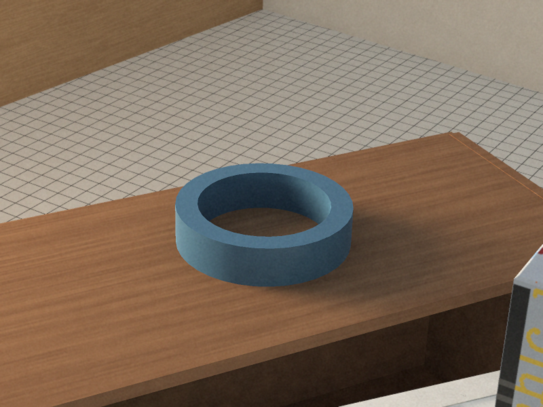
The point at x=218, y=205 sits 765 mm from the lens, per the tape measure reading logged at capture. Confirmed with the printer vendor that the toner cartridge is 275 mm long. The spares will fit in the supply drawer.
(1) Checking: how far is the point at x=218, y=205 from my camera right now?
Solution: 765 mm
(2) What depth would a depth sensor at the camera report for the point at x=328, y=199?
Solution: 739 mm
